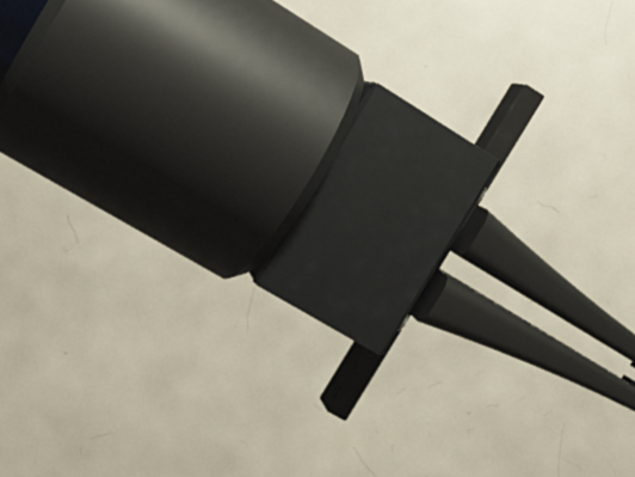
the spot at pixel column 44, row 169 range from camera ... 25.7 centimeters
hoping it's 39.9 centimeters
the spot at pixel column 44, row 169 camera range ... 25.7 centimeters
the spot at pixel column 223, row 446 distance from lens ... 53.3 centimeters
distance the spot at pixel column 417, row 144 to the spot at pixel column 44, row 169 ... 8.1 centimeters
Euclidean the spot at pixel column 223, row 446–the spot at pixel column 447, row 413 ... 10.1 centimeters
